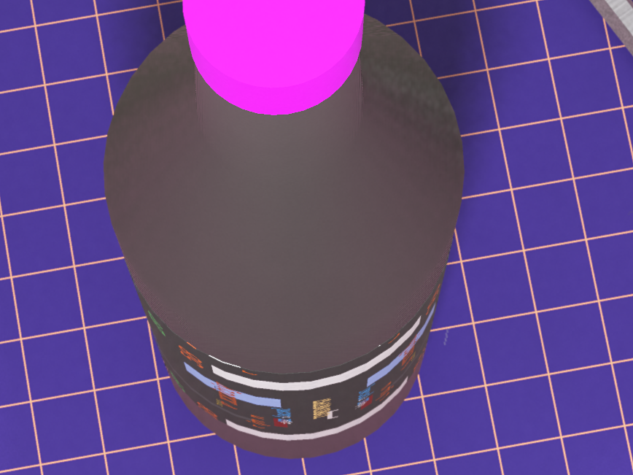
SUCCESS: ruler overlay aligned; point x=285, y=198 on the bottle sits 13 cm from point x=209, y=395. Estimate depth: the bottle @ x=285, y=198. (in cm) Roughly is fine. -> That's 40 cm.
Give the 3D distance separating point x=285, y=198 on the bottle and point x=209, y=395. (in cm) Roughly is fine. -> I'll go with the given 13 cm.
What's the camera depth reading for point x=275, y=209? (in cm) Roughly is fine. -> 40 cm from the camera.
